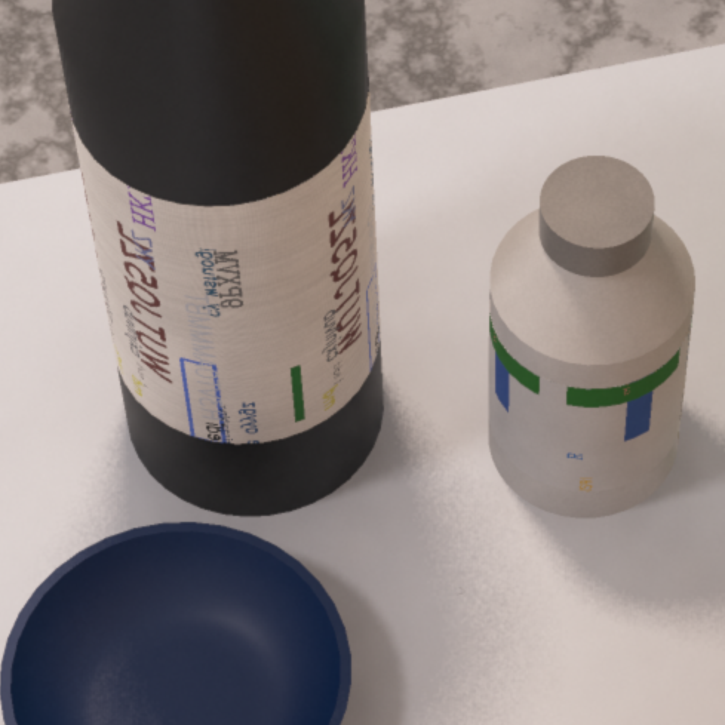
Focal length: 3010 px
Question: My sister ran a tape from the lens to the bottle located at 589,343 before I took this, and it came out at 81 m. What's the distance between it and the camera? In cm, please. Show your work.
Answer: 81 m can't be right, so I'll go by the picture.
Real size ≈ 5.4 cm
Edges: (490, 335), (689, 338)
Size in pixels = √((689 - 490)² + (338 - 335)²) = 199 px
Distance = focal length · real size / size in pixels = 3010 · 5.4 / 199 = 81.7 cm
